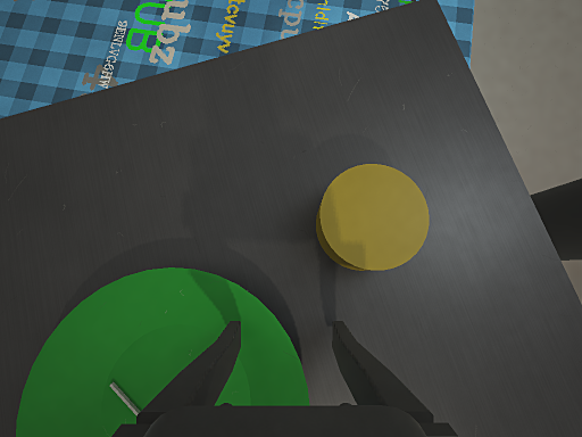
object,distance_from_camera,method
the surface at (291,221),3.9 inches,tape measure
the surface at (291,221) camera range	3.9 inches
